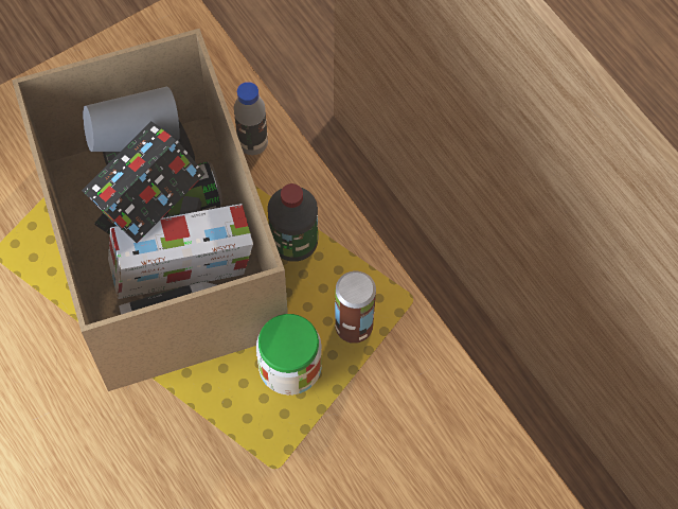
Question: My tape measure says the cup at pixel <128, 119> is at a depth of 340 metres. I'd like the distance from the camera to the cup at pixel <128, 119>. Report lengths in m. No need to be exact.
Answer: It looks closer to 1.7 metres, so I'd double-check that 340 metres.

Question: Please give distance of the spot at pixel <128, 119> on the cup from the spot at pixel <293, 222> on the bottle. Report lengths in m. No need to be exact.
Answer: 0.3 metres

